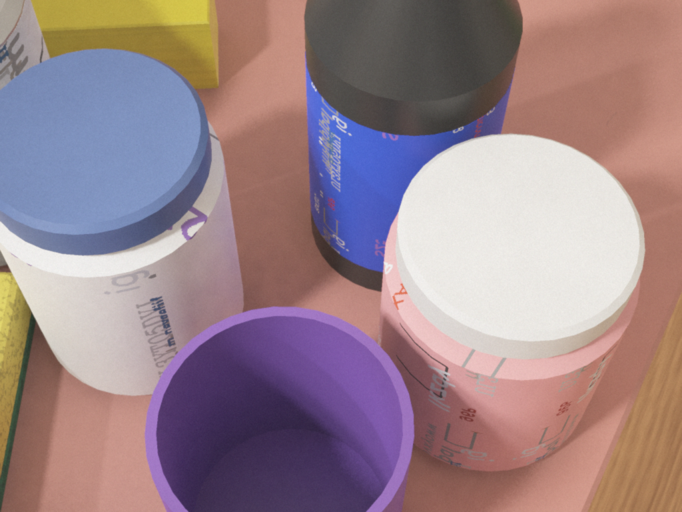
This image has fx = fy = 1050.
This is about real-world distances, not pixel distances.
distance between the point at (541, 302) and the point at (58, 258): 0.137 metres
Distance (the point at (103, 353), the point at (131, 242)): 0.062 metres
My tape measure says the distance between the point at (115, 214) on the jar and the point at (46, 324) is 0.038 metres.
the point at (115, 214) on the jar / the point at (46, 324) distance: 0.038 metres
